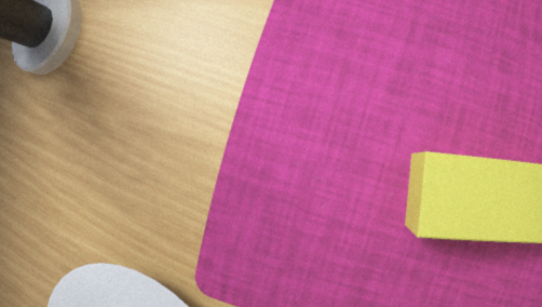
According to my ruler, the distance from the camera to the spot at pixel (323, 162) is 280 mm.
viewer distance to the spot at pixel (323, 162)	280 mm
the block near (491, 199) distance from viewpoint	208 mm
